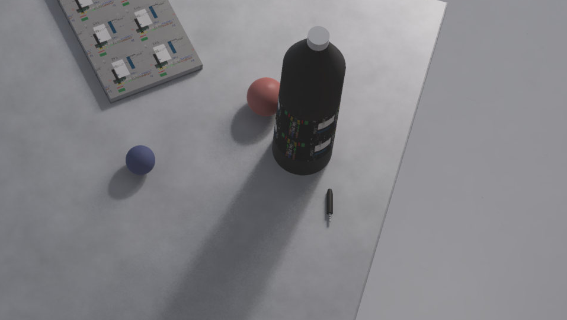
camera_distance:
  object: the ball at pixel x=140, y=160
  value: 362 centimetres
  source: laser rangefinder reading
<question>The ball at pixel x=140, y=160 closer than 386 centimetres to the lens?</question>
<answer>Yes.</answer>
